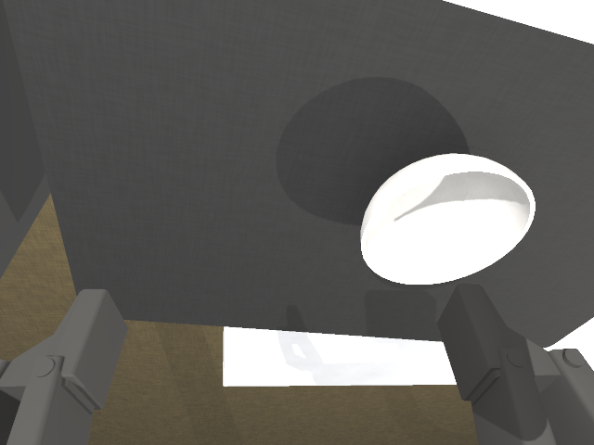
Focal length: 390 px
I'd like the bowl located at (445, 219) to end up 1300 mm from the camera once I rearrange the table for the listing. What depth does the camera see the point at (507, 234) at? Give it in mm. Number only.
281

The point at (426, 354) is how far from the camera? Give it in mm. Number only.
500

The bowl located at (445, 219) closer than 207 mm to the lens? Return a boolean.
false

